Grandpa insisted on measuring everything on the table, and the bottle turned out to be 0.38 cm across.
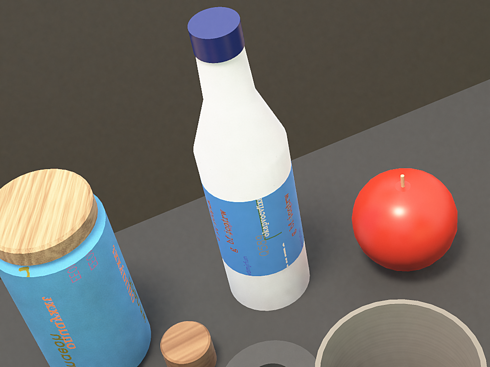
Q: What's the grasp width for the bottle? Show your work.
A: 0.38 cm can't be right, so I'll go by the picture.
Distance ≈ 56.8 cm
Endpoints: (197, 166), (289, 150)
Apparent span = √((289 - 197)² + (166 - 150)²) = 93 px
Focal length ≈ 910 px
True span = distance × apparent span / focal length = 56.8 × 93 / 910 = 5.8 cm
